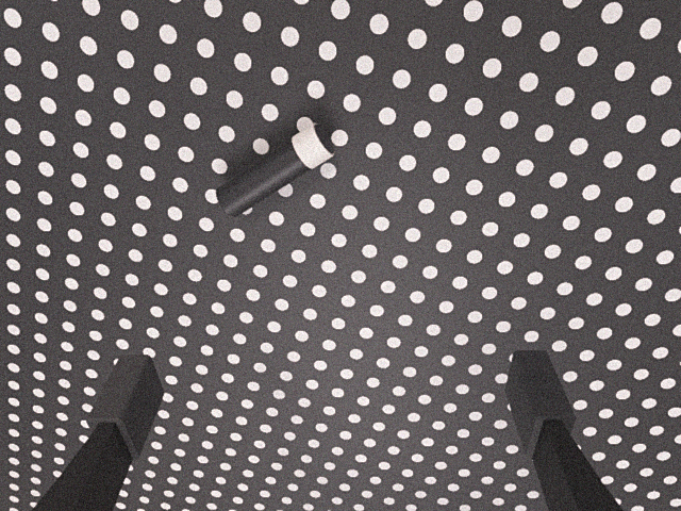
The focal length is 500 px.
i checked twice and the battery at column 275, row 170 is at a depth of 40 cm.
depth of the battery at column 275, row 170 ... 40 cm
